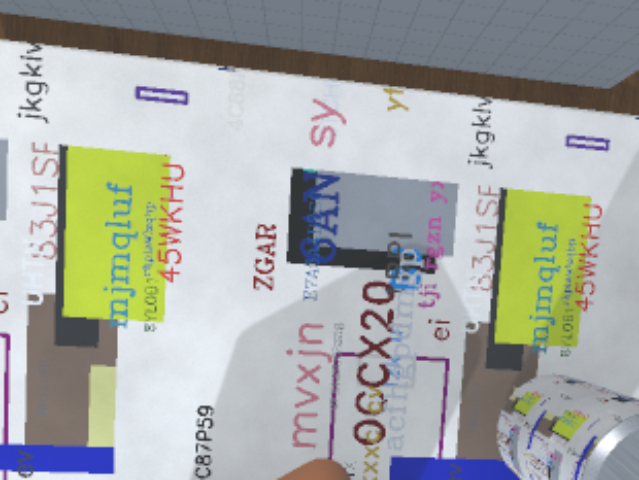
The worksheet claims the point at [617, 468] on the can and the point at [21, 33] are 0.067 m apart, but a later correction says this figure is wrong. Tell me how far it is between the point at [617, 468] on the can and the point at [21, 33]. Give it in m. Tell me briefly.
About 1.072 m.

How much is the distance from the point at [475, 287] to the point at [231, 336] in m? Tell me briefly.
Around 0.136 m.

